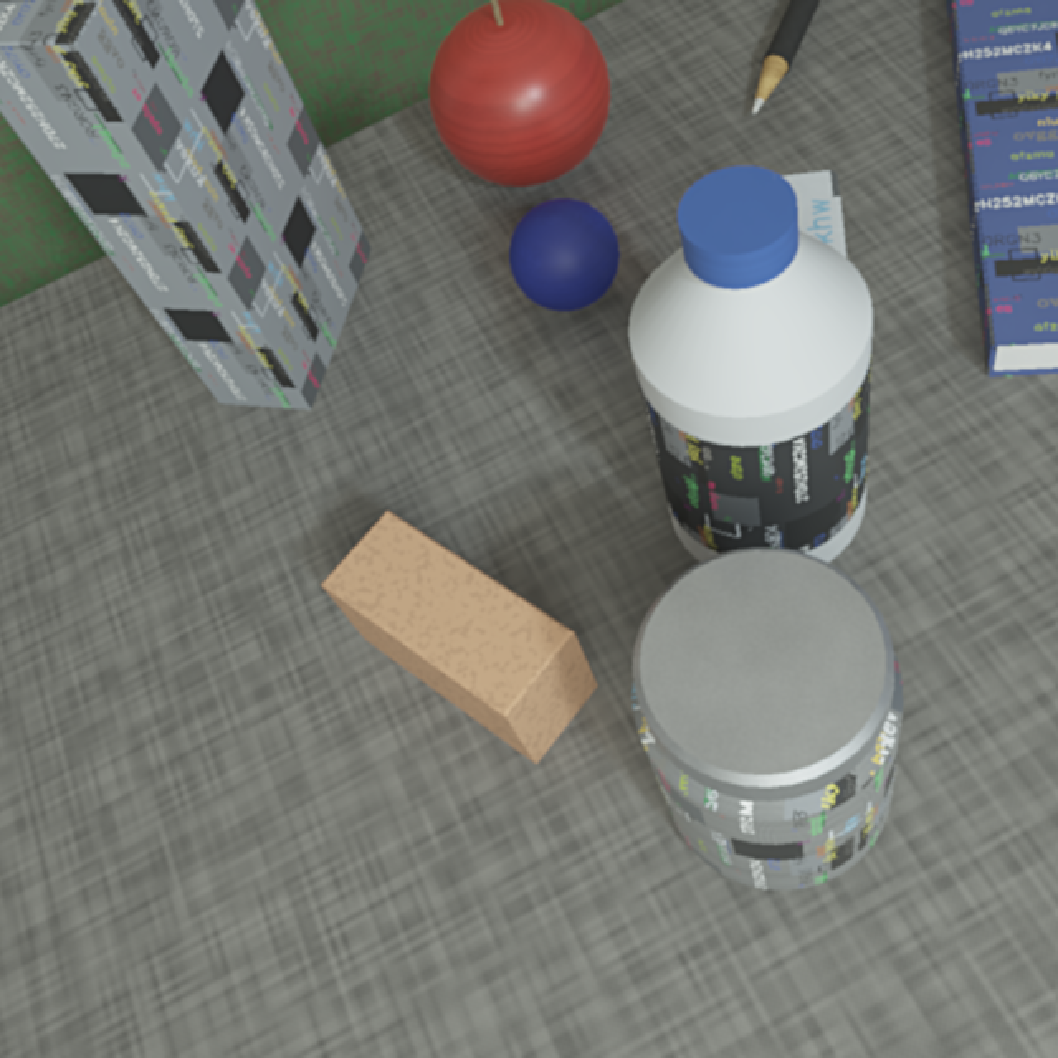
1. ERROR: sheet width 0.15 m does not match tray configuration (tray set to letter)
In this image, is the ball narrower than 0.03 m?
No
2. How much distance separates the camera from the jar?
0.28 m
